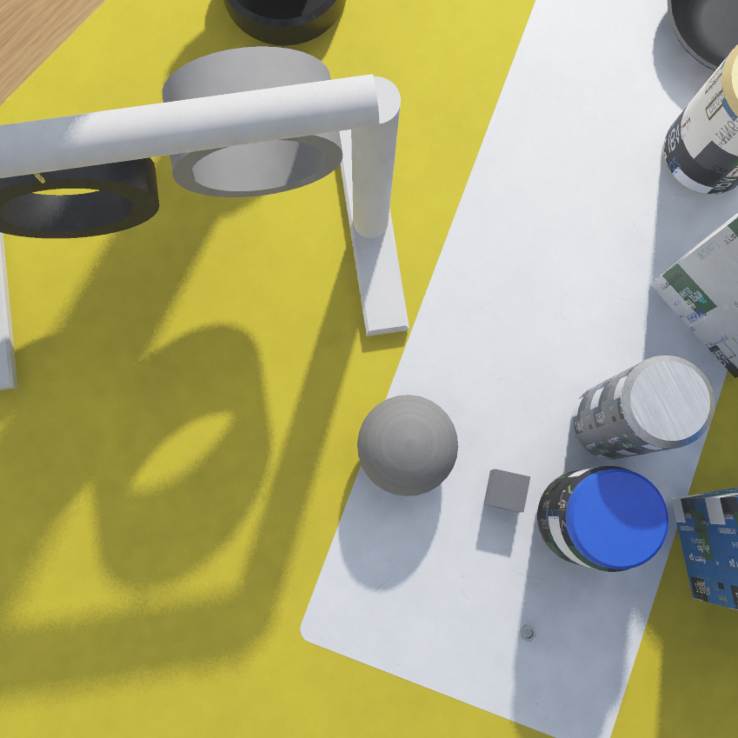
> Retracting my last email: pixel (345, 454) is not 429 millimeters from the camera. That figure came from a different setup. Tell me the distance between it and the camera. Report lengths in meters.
Roughly 0.661 m.
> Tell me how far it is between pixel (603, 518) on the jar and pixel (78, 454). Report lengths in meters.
Roughly 0.354 m.
